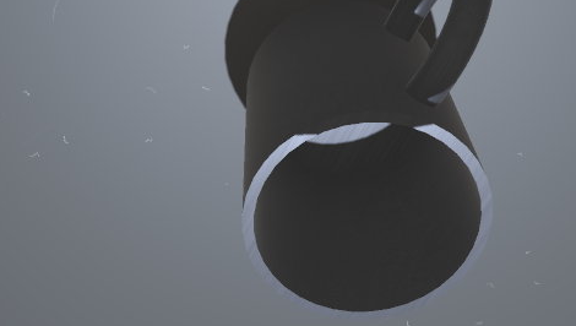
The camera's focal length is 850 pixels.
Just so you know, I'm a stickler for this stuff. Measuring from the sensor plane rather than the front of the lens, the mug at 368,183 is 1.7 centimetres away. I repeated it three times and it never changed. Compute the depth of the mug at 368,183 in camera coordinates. That 1.7 centimetres doesn't fit this picture. I'd estimate 29.4 centimetres.
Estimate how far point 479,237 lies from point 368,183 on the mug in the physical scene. 7.2 centimetres
